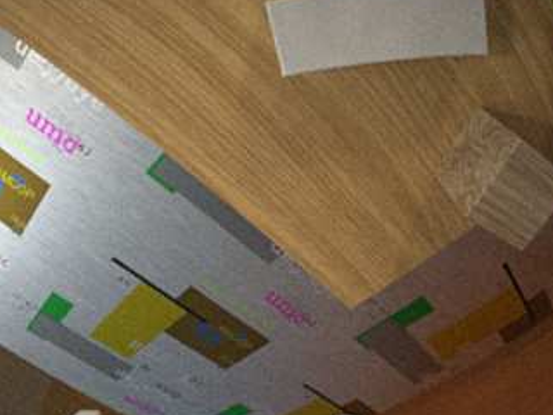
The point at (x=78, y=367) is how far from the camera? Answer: 12.5 inches
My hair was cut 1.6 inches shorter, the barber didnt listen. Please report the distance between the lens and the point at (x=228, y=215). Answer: 9.6 inches
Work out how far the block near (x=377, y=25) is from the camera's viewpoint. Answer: 6.5 inches
